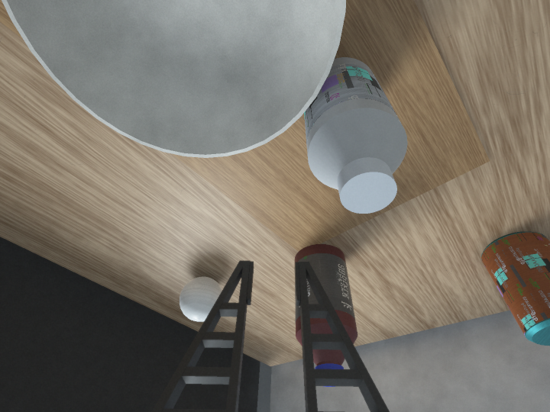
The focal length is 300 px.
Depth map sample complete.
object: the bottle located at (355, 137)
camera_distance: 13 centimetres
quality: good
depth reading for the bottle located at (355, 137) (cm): 13
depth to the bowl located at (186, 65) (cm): 18.5
